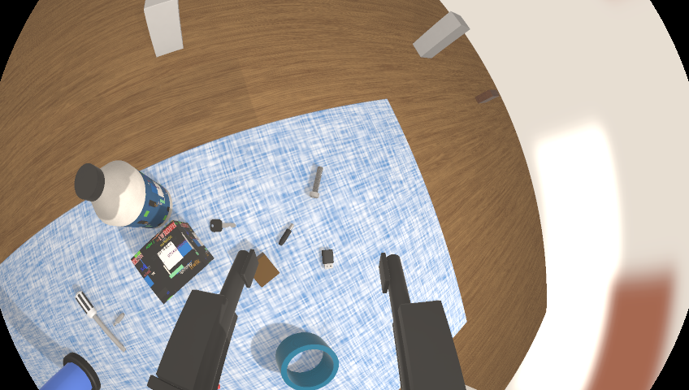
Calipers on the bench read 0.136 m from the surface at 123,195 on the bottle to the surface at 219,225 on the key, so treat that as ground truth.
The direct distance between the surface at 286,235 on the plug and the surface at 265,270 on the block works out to 0.055 m.
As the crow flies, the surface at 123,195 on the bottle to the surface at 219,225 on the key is 0.136 m.
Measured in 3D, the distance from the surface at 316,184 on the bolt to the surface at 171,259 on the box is 0.2 m.
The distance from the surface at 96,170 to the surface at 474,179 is 2.126 m.
